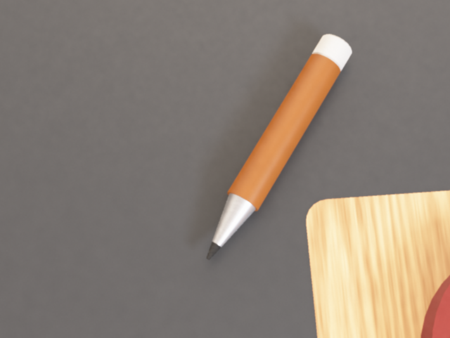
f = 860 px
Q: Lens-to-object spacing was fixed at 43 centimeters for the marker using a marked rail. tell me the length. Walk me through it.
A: Depth ≈ 43.0 cm (as stated)
Edges: (207, 259), (340, 38)
Span in the image = √((340 - 207)² + (259 - 38)²) = 258 px
True span = depth × span in the image / focal length = 43.0 × 258 / 860 = 12.9 cm
